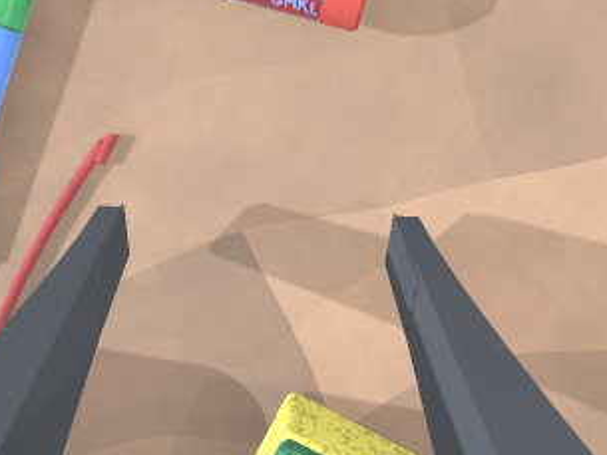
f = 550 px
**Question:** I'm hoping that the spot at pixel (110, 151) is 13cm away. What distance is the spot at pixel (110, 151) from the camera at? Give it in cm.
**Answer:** 16

